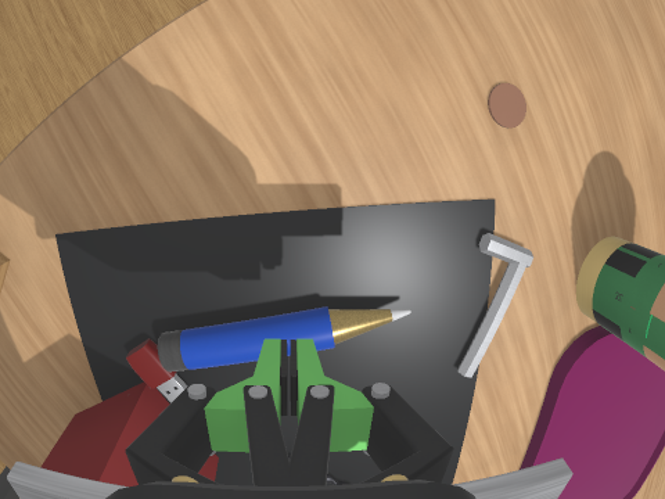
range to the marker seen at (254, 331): 15.4 centimeters
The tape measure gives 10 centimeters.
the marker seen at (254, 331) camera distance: 10 centimeters
